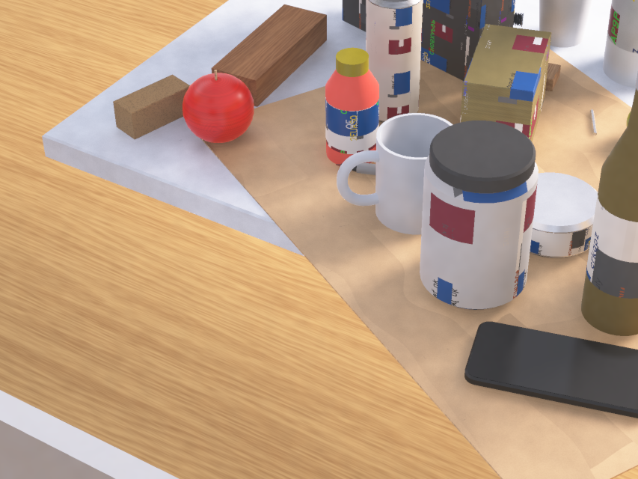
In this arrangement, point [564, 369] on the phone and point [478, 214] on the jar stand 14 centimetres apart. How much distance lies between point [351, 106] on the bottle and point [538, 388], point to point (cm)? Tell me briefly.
The 3D distance between point [351, 106] on the bottle and point [538, 388] comes to 35 centimetres.
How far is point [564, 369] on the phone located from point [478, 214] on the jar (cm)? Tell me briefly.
The distance from point [564, 369] on the phone to point [478, 214] on the jar is 14 centimetres.
